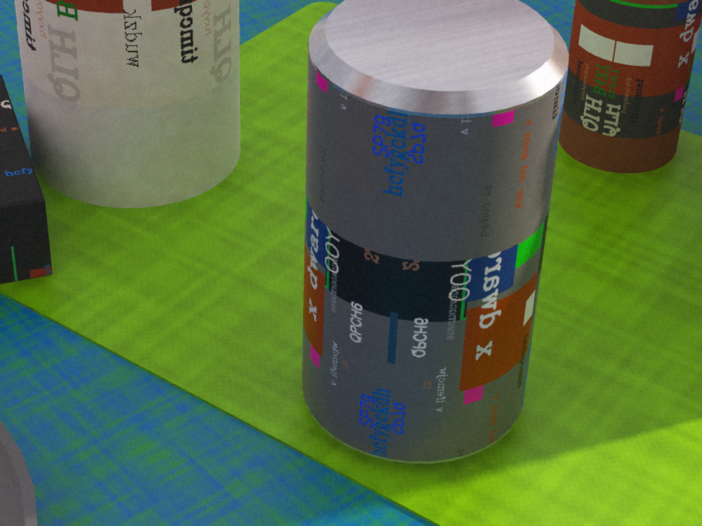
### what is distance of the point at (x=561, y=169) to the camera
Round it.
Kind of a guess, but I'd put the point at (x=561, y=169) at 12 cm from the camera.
approximately 57 cm

